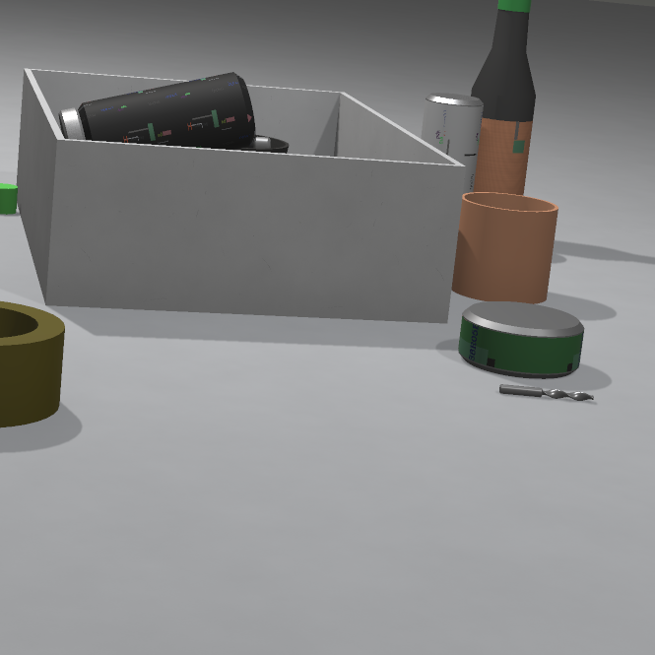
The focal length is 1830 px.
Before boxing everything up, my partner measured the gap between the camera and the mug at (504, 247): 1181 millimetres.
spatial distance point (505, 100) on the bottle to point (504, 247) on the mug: 215 millimetres
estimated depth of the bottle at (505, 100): 1360 millimetres
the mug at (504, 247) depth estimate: 1181 millimetres
